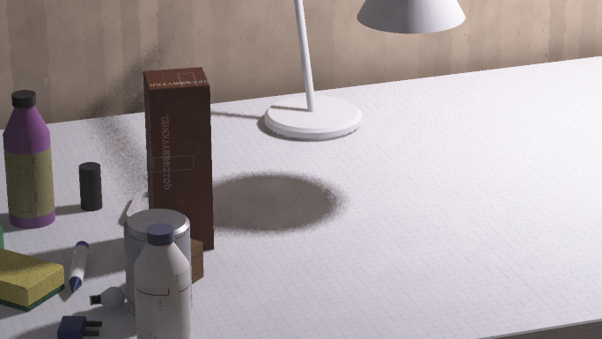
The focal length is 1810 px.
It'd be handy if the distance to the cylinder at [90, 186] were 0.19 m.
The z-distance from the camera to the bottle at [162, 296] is 1.92 m.
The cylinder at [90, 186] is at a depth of 2.29 m.
